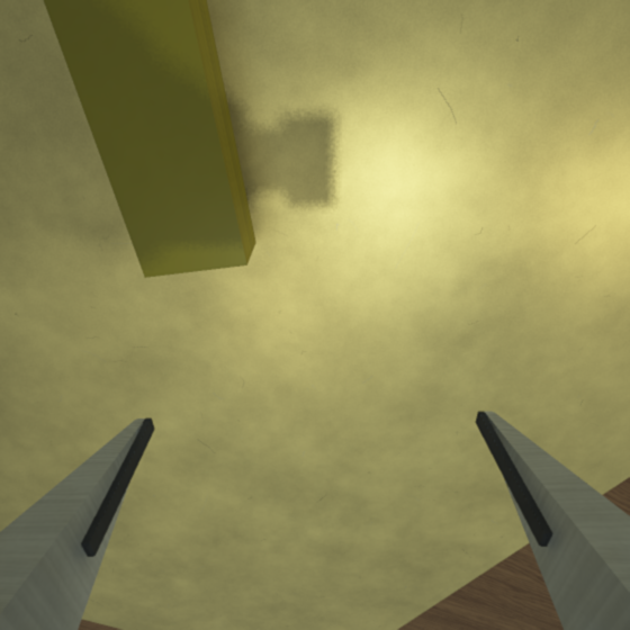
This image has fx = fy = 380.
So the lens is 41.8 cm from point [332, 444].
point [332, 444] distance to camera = 41.8 cm
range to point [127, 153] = 22.8 cm
